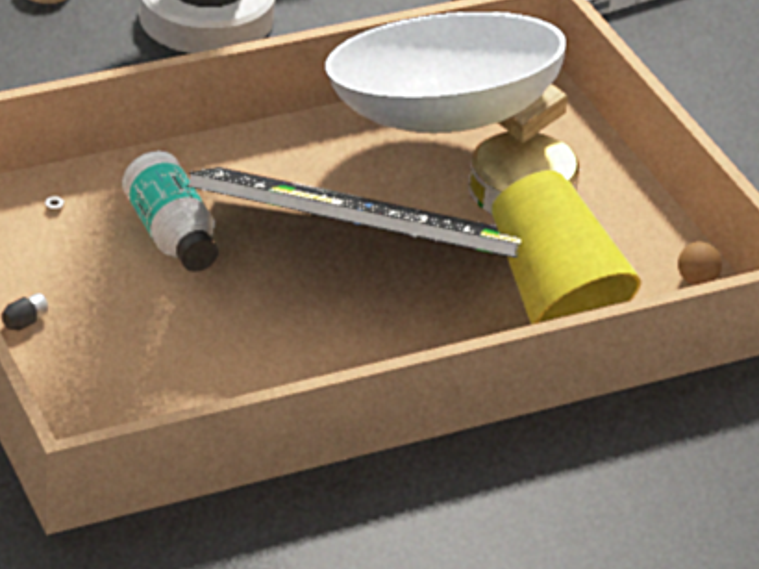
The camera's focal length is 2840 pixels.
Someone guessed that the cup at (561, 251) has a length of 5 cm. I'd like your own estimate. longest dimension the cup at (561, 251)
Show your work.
Distance from the camera ≈ 211.0 cm
Endpoints: (540, 173), (588, 309)
Span in pixels = √((588 − 540)² + (309 − 173)²) = 144 px
Real span = distance from the camera × span in pixels / focal length = 211.0 × 144 / 2840 = 10.7 cm
